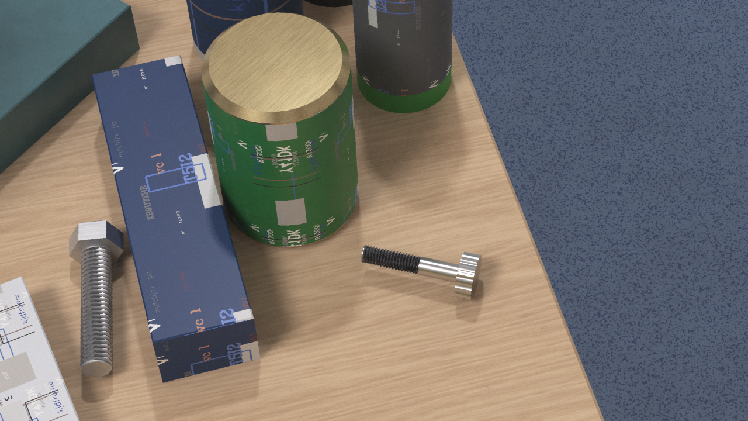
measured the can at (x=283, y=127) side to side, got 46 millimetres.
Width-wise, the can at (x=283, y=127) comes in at 46 millimetres.
